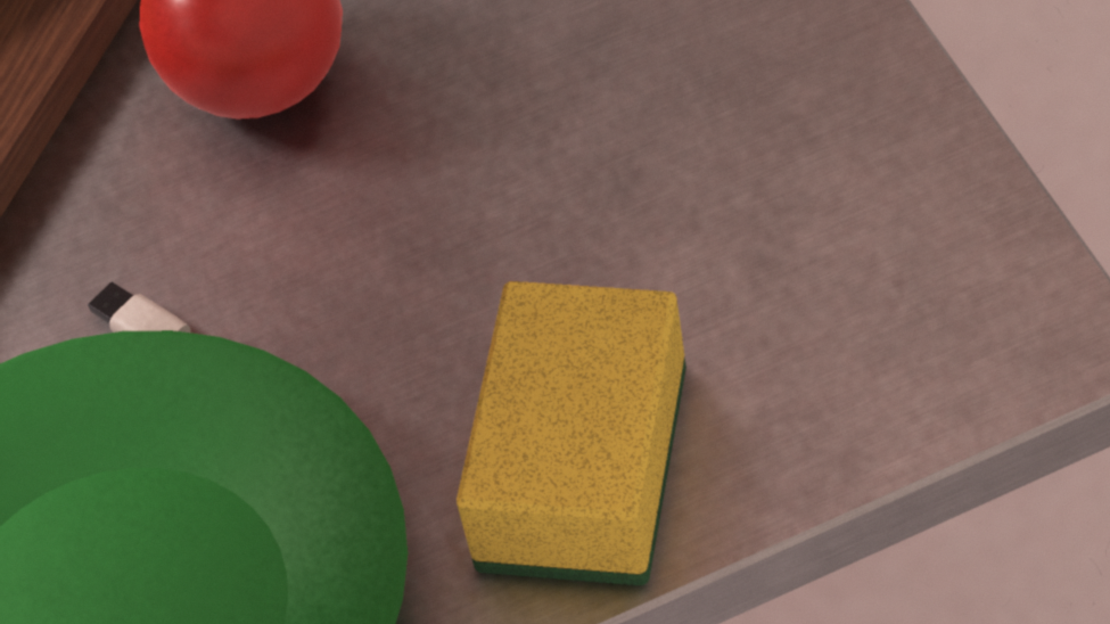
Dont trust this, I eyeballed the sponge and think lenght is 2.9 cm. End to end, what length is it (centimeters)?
9.4 cm.
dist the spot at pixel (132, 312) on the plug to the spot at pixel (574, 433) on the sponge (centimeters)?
17.8 cm.
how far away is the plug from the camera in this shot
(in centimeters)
97.3 cm.
